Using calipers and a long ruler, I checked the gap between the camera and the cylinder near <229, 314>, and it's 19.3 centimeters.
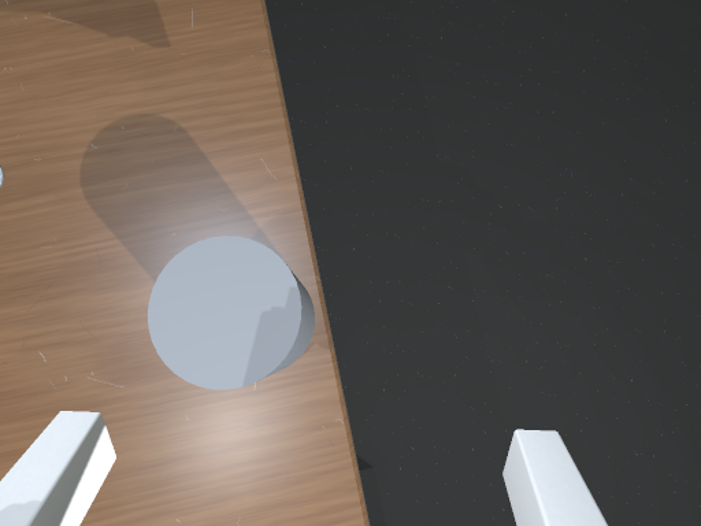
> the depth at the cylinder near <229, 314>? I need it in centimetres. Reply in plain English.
You said it's 19.3 centimeters.
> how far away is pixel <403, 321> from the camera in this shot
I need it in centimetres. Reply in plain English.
That's 113.8 centimeters.
